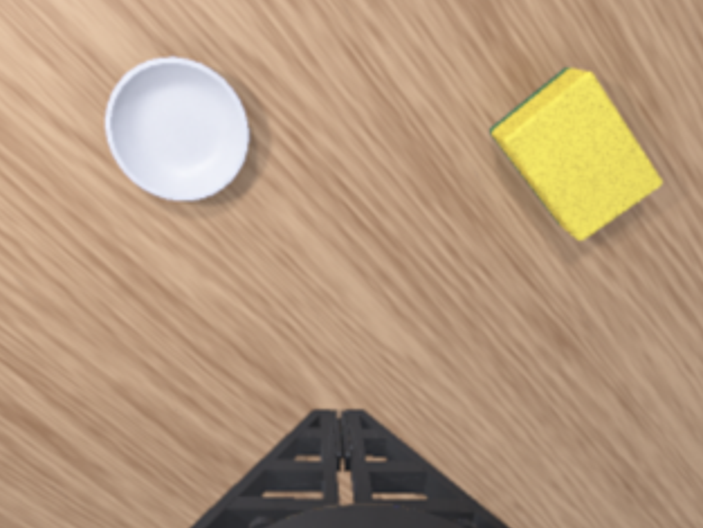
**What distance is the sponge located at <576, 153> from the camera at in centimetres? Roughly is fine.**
38 centimetres

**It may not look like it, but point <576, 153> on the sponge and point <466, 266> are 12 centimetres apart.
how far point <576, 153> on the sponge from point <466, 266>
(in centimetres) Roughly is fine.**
12 centimetres

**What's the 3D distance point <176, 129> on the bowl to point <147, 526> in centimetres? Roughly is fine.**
43 centimetres

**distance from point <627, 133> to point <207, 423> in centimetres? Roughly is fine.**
42 centimetres

